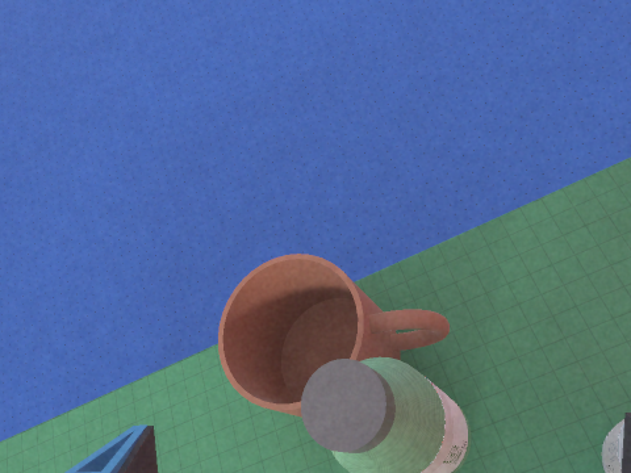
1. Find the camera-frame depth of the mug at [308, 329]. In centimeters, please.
Around 36.6 cm.
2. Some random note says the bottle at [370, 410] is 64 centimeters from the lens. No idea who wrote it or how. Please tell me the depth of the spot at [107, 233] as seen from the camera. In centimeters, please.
That's 153 cm.
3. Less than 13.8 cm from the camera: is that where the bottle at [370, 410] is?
no
